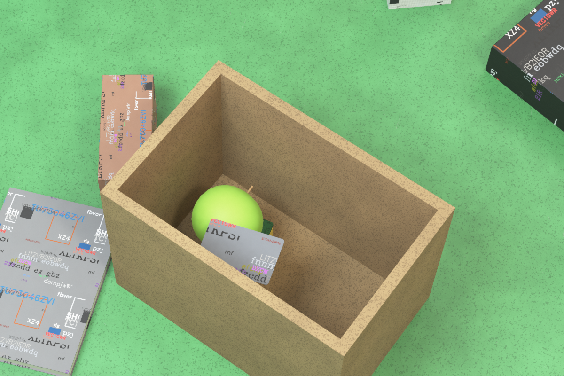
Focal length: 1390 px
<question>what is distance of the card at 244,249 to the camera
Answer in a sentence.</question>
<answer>Relative to the camera, the card at 244,249 sits at a depth of 1.5 meters.</answer>
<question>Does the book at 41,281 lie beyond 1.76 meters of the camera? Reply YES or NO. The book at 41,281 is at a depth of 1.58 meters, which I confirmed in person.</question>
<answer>NO.</answer>
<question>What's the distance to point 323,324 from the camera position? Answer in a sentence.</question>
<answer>The distance from the camera to point 323,324 is 1.58 meters.</answer>
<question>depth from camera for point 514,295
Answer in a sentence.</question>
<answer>Point 514,295 is at a depth of 1.61 meters.</answer>
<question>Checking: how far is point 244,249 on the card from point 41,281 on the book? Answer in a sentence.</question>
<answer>A string stretched from point 244,249 on the card to point 41,281 on the book would measure 0.25 meters.</answer>
